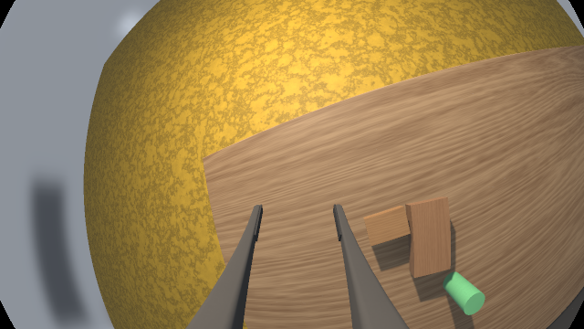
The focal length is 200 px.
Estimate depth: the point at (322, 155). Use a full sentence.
The point at (322, 155) sits 309 millimeters from the camera.
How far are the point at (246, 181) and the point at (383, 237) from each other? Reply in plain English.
Straight-line distance, the point at (246, 181) to the point at (383, 237): 239 millimeters.
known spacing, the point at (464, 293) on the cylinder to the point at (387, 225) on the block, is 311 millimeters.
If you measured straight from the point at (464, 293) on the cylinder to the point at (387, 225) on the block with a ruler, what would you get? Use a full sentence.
A string stretched from the point at (464, 293) on the cylinder to the point at (387, 225) on the block would measure 311 millimeters.
